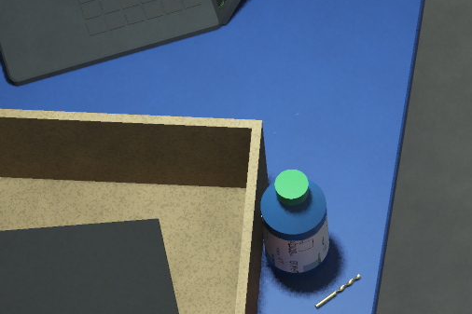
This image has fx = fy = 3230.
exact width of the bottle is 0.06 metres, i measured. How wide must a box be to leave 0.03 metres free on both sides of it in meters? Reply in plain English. Going by the figure you gave, it's 0.12 metres.
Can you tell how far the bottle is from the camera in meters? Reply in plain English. The depth is 2.97 metres.
